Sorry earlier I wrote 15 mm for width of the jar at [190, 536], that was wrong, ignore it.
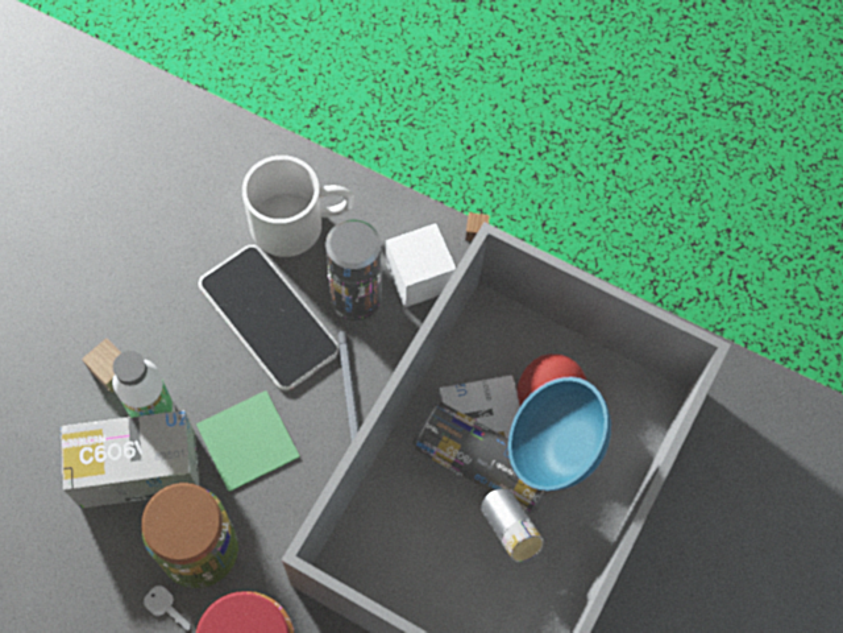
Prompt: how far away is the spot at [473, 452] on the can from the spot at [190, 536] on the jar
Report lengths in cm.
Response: 27.2

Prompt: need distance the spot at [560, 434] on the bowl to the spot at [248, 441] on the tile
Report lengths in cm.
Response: 31.3

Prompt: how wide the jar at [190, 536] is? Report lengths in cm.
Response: 7.3

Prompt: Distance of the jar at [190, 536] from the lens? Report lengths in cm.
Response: 105.2

